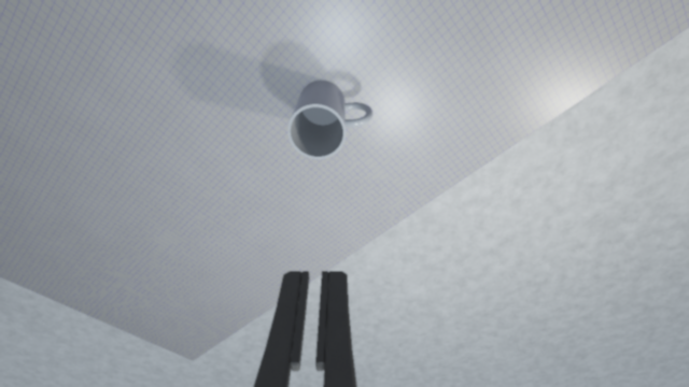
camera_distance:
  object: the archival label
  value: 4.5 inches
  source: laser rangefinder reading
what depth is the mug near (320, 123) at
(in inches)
18.8 inches
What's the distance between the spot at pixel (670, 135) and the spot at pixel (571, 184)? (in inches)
15.7 inches
